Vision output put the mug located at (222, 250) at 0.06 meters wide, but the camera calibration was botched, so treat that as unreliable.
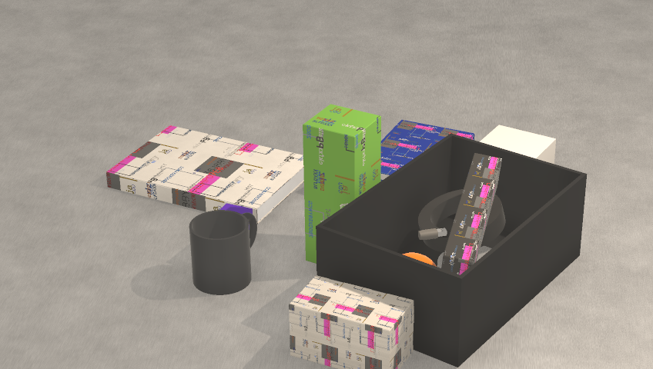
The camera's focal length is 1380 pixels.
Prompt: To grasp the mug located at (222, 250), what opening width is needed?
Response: 0.07 meters

